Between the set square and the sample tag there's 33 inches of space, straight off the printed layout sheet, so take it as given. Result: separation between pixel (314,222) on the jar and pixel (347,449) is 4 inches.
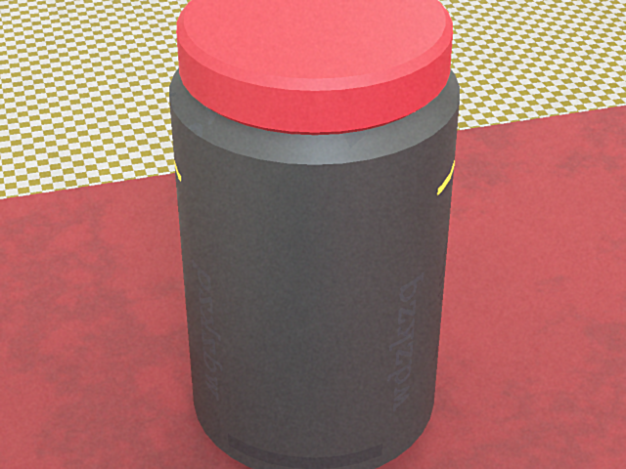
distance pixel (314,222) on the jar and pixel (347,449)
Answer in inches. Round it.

Straight line: 4 inches.

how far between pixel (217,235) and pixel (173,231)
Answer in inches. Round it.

Straight line: 8 inches.

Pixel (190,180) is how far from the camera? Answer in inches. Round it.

The depth is 15 inches.

